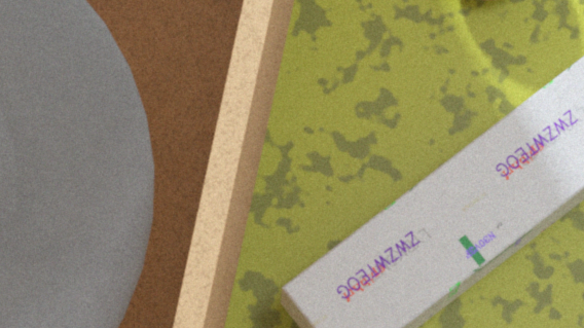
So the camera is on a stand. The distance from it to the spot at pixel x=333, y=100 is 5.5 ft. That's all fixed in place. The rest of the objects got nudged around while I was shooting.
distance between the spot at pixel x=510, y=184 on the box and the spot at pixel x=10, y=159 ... 0.8 ft
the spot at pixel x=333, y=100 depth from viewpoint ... 5.5 ft
